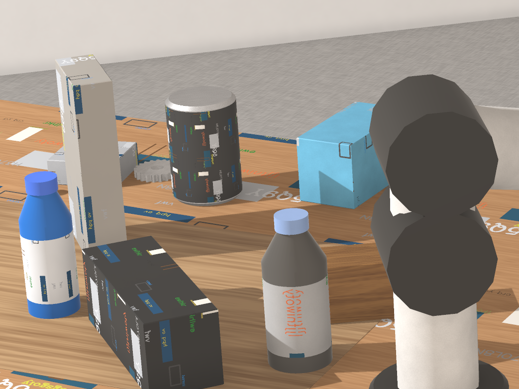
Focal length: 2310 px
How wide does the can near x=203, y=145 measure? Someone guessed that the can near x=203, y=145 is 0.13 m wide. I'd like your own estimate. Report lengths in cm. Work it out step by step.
Depth ≈ 240.4 cm
Edges: (168, 148), (239, 143)
Apparent size = √((239 − 168)² + (148 − 143)²) = 71 px
Actual size = depth × apparent size ÷ focal length = 240.4 × 71 ÷ 2310 = 7.4 cm
